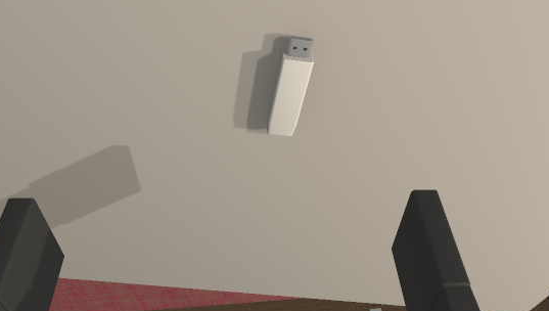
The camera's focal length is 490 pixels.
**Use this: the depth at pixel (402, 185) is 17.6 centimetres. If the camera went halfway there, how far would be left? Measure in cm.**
It works out to 8.8 centimetres.

